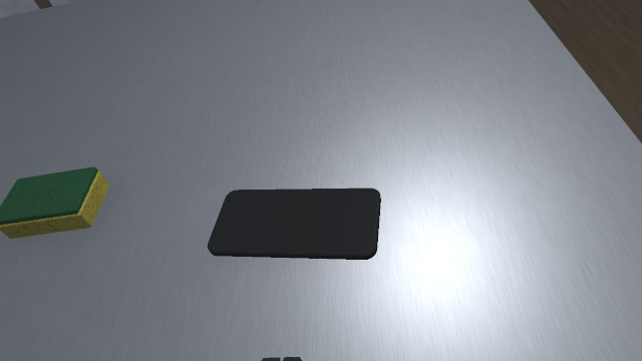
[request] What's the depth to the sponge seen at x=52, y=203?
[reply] Roughly 415 millimeters from the viewpoint.
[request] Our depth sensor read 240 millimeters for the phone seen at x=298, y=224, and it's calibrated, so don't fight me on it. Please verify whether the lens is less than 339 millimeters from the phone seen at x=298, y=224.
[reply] Yep
